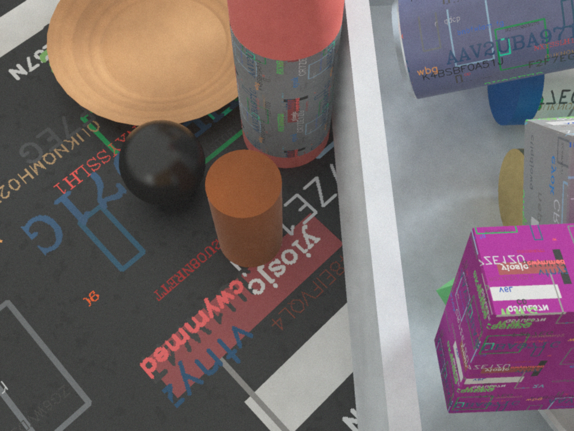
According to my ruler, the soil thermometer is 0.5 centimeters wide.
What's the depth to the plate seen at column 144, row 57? The camera is separated from the plate seen at column 144, row 57 by 49.4 centimeters.
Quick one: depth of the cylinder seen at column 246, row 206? The distance between the lens and the cylinder seen at column 246, row 206 is 35.7 centimeters.
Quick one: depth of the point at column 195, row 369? The depth at the point at column 195, row 369 is 40 centimeters.
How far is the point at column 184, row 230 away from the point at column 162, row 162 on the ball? The point at column 162, row 162 on the ball and the point at column 184, row 230 are 5.9 centimeters apart.
